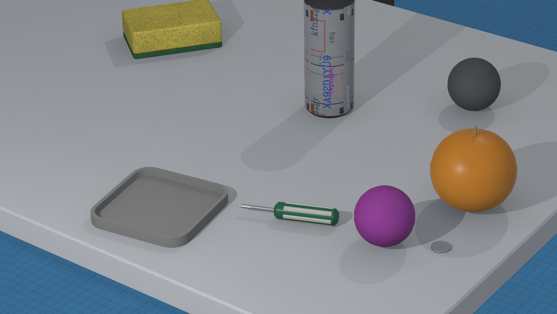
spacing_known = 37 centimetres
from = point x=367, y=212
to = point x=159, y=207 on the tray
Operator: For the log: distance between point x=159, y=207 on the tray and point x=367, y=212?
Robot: 37 centimetres
